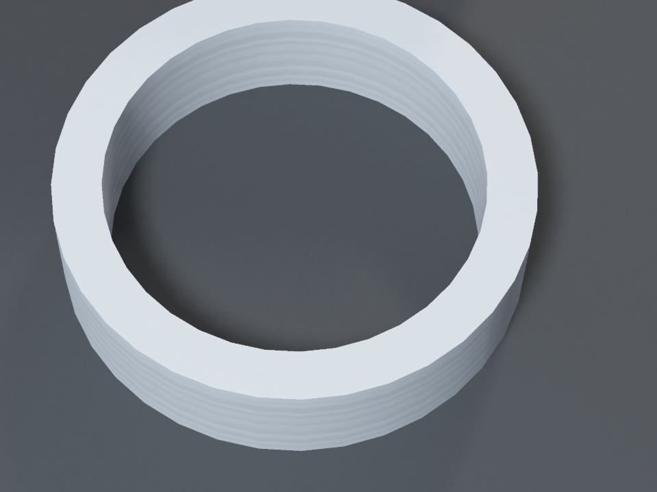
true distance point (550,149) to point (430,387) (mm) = 69
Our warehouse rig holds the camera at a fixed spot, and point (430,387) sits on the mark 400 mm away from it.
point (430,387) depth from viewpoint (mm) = 400
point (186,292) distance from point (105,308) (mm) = 32
